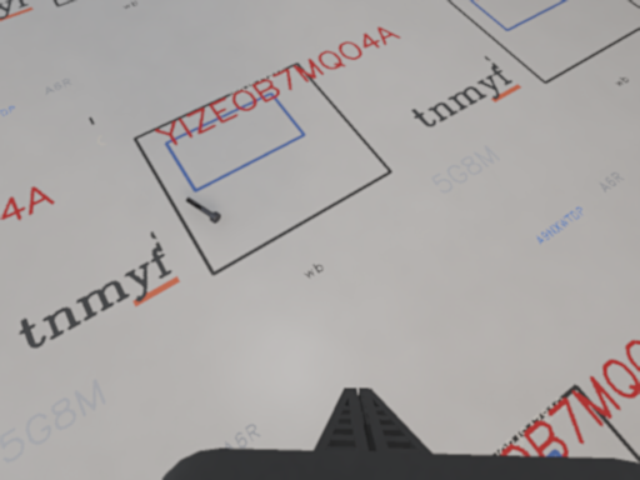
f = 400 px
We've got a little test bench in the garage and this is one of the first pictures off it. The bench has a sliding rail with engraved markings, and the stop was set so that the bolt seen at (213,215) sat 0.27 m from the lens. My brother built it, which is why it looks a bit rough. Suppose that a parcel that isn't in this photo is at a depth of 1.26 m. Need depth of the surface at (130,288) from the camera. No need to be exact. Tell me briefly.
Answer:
The camera is 0.26 m from the surface at (130,288).
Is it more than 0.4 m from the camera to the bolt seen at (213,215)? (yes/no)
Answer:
no
